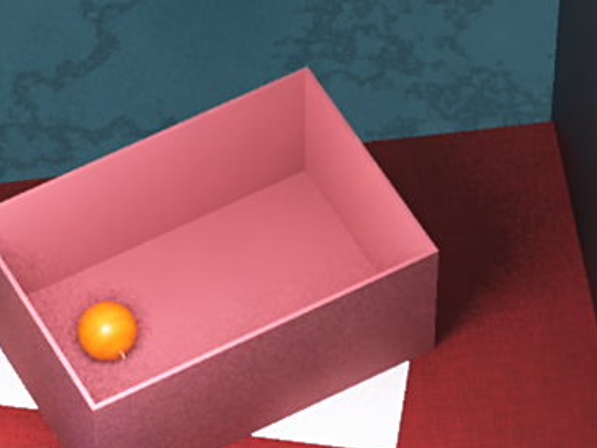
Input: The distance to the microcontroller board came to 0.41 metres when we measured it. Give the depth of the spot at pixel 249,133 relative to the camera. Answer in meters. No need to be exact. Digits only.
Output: 4.7
